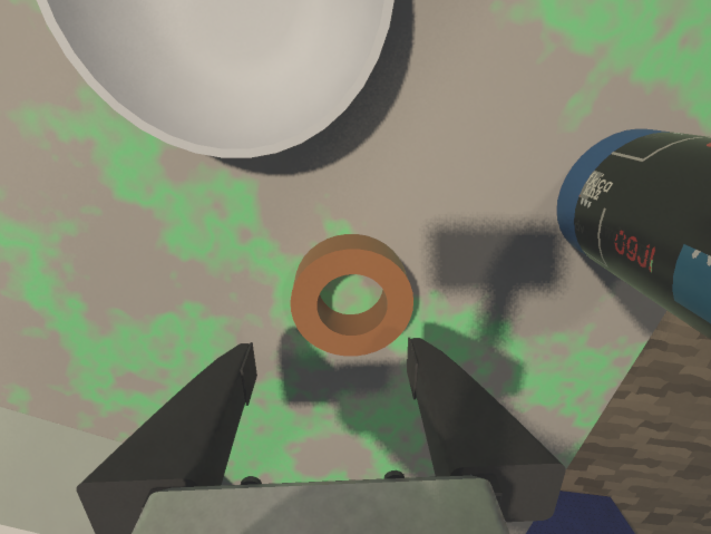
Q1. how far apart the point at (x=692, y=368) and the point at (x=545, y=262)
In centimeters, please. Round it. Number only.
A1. 133

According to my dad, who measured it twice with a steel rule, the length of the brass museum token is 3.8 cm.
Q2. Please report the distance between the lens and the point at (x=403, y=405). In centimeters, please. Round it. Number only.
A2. 23

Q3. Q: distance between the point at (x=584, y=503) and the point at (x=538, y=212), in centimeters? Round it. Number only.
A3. 154

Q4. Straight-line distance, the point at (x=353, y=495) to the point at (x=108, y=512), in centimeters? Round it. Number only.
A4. 7

